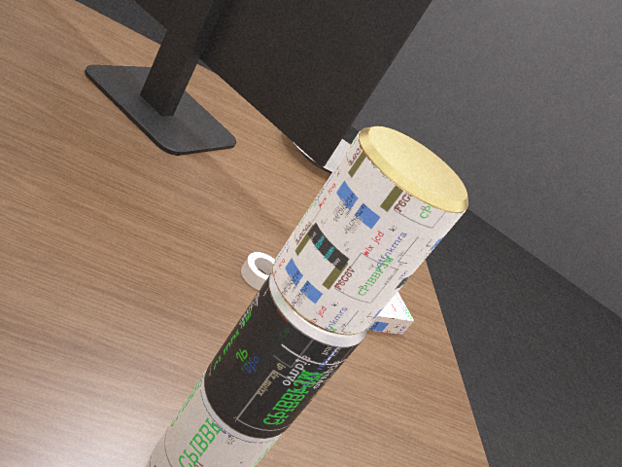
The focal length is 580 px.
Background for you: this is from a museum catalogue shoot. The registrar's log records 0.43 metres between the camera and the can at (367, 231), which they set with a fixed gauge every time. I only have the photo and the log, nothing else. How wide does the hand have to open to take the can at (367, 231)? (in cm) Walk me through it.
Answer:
Distance = 43.0 cm (from the question)
Opposite edges: (314, 199), (417, 268)
Size in pixels = sqrt((417 - 314)^2 + (268 - 199)^2) = 124 px
Actual size = distance * size in pixels / focal length = 43.0 * 124 / 580 = 9.2 cm
